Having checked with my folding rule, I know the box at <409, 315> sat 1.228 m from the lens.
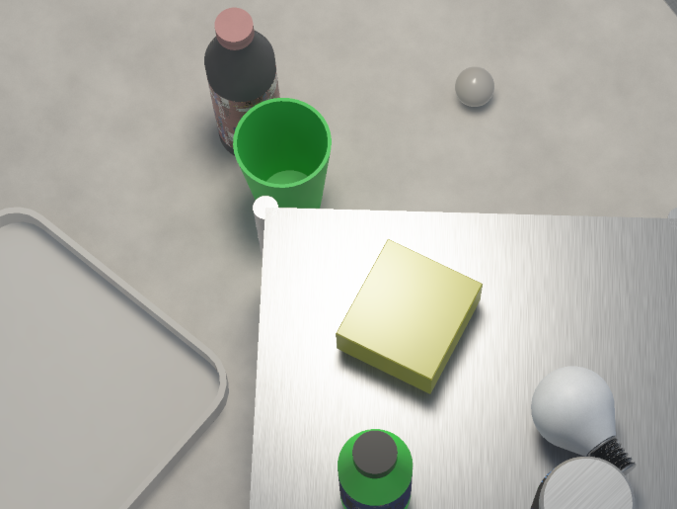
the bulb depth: 1.184 m
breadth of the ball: 0.033 m
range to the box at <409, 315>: 1.228 m
